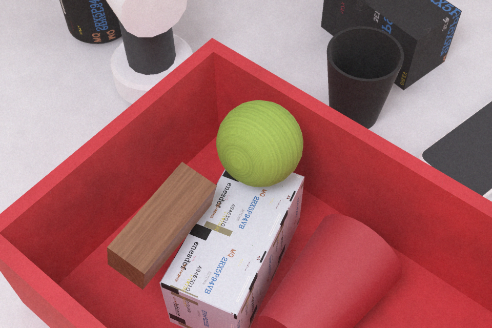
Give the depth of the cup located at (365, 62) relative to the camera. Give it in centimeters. 66
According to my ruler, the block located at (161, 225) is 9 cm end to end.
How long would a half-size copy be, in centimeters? 4.5
